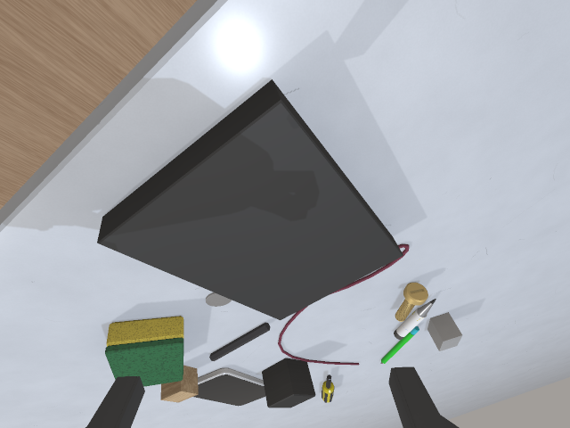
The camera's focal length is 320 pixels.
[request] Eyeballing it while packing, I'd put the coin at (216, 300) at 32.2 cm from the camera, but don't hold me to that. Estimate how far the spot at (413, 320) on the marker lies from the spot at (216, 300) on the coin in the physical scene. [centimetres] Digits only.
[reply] 25.4
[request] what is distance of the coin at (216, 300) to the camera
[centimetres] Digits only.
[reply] 27
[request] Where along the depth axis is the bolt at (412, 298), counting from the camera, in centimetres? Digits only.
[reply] 32.1
